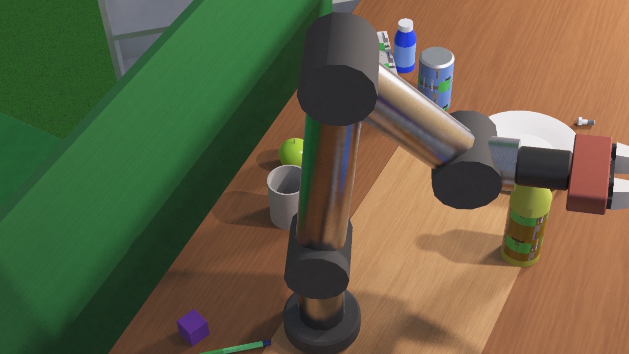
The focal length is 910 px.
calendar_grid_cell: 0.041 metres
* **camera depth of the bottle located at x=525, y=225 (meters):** 1.44
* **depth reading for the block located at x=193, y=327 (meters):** 1.407
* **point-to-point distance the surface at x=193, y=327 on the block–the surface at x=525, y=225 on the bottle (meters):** 0.546
